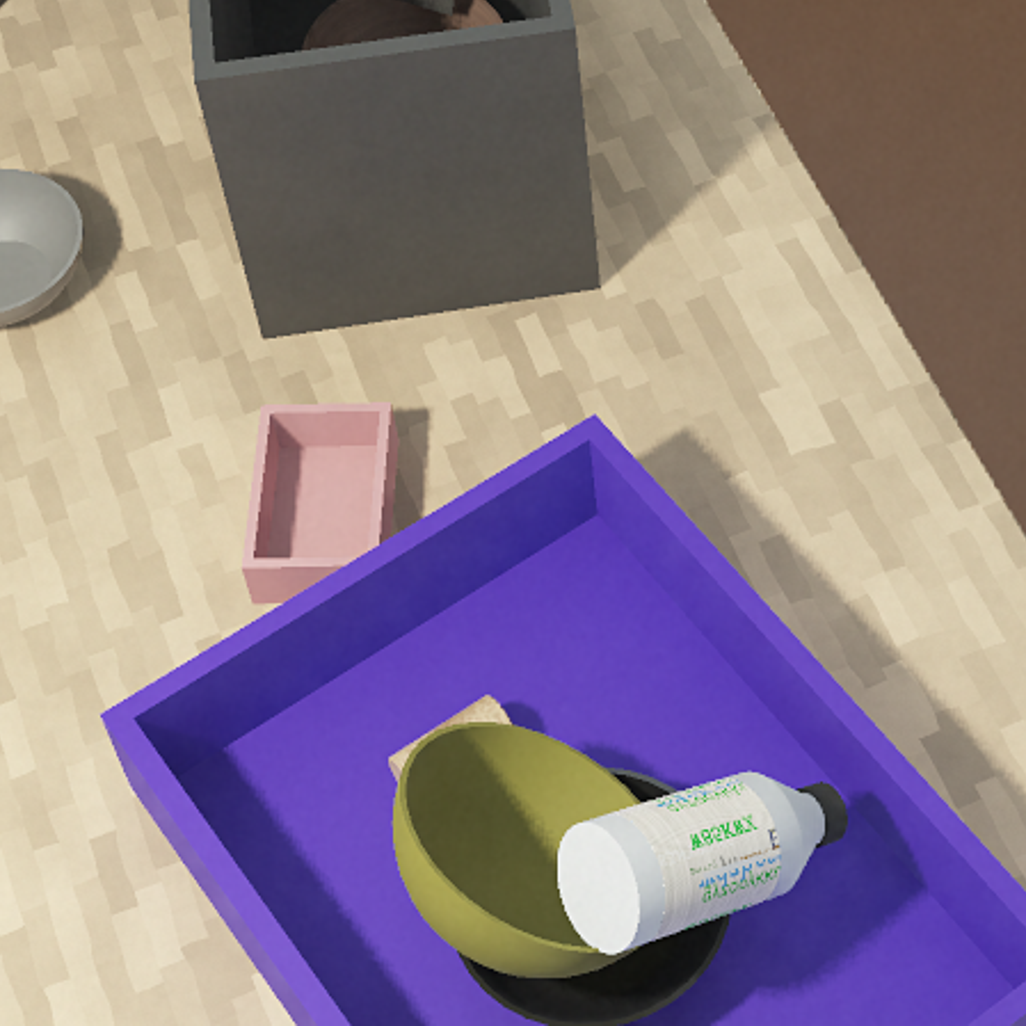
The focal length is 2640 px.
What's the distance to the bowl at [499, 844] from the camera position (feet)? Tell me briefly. About 4.3 feet from the camera.
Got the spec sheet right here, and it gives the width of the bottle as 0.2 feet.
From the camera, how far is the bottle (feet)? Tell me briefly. 4 feet.
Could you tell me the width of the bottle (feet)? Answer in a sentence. I'll go with the given 0.2 feet.
